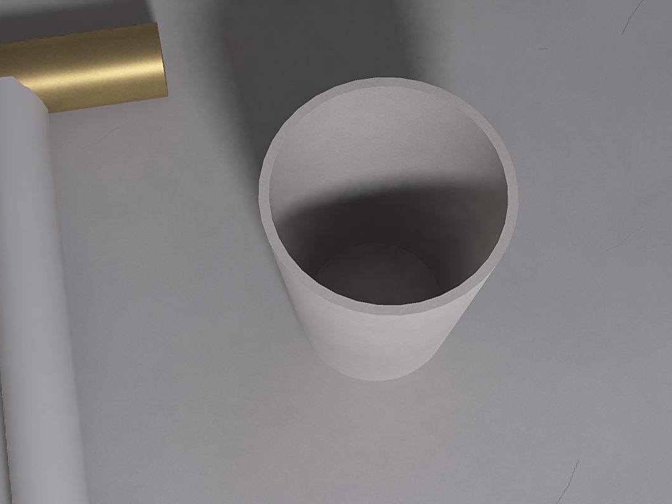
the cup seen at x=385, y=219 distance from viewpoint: 51.9 centimeters
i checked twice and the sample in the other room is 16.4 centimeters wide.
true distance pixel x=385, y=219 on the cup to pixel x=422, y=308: 9.9 centimeters
